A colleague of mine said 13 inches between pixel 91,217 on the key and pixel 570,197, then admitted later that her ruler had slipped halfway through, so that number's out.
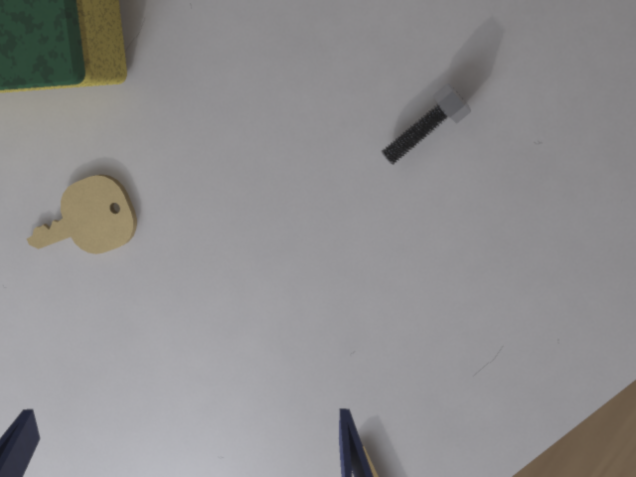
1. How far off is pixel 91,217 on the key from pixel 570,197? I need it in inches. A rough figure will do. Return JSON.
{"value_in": 6}
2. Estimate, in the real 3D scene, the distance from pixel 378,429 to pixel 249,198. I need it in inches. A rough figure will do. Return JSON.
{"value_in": 4}
